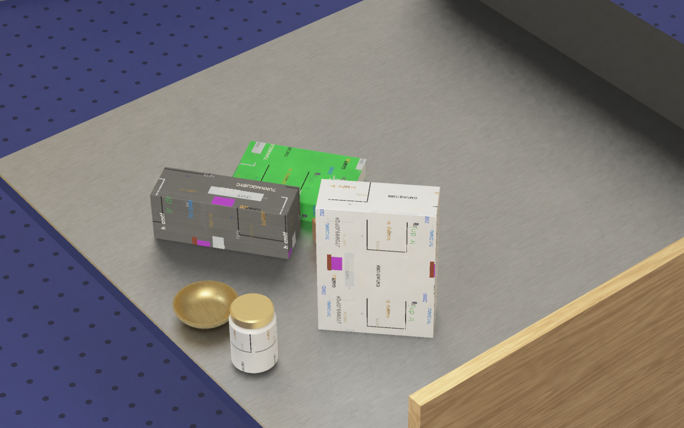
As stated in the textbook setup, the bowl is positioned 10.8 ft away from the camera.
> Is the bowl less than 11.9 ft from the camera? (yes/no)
yes
